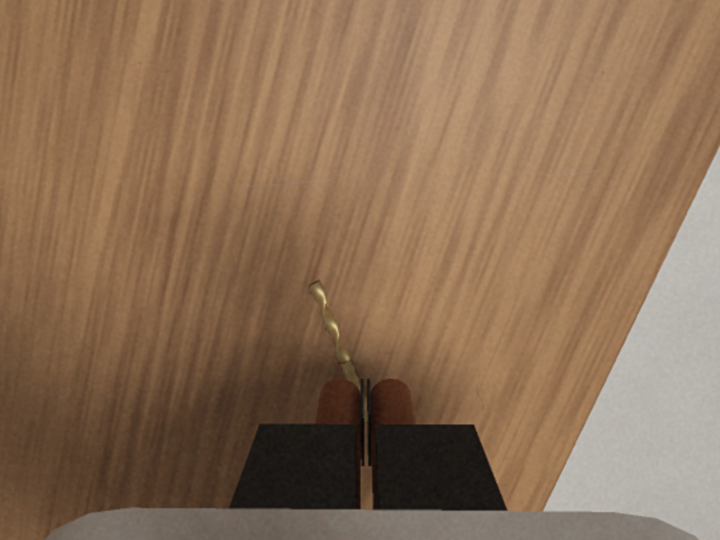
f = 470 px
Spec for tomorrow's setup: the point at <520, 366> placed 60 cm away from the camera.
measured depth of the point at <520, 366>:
19 cm
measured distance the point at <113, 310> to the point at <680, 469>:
25 cm
